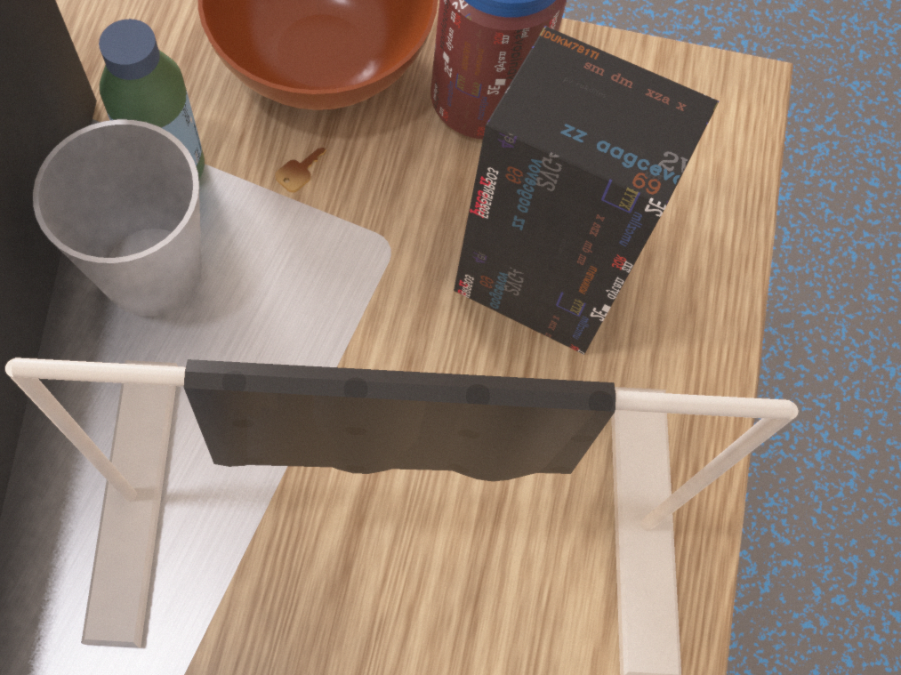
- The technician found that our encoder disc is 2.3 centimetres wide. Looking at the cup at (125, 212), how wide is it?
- 10.8 centimetres
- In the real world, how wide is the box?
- 8.7 centimetres
